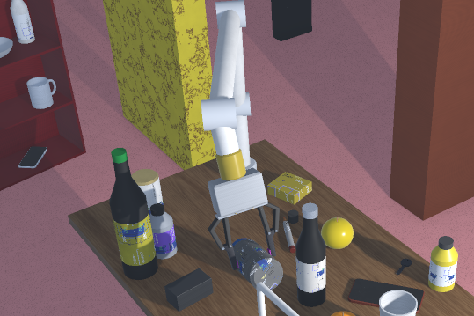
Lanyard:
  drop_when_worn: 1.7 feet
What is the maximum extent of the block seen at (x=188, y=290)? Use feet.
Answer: 0.3 feet.
